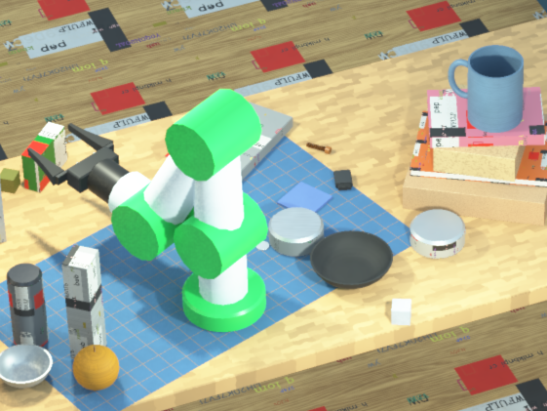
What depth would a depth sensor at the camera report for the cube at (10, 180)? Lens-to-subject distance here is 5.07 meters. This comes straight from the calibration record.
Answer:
5.07 meters
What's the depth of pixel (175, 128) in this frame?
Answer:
4.62 meters
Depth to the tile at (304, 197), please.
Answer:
5.05 meters
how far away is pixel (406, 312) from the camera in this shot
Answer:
4.8 meters
